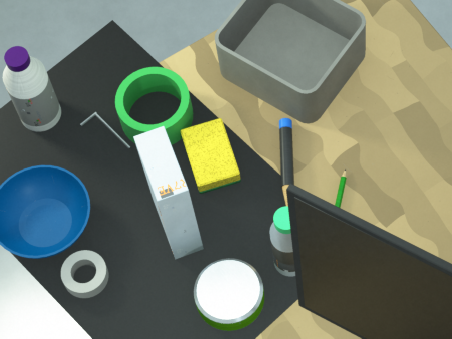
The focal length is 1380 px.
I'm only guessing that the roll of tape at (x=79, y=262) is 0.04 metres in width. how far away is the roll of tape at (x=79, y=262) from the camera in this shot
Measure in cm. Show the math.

True size ≈ 5.6 cm
Edges: (64, 284), (105, 264)
Size in the image = √((105 − 64)² + (284 − 264)²) = 46 px
Depth = focal length × true size / size in the image = 1380 × 5.6 / 46 = 168.0 cm
